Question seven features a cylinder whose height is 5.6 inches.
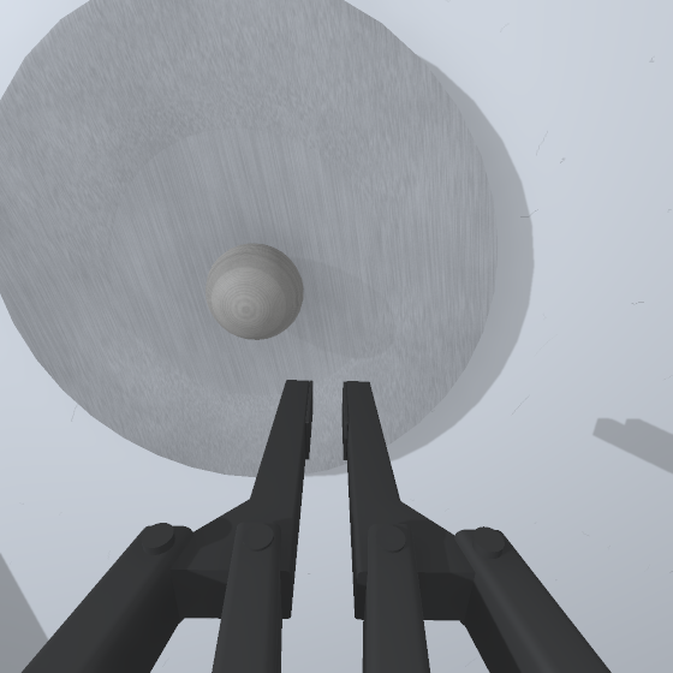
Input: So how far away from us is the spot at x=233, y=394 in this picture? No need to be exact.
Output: 9 inches
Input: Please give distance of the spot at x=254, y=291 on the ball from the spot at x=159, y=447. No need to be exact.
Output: 5 inches
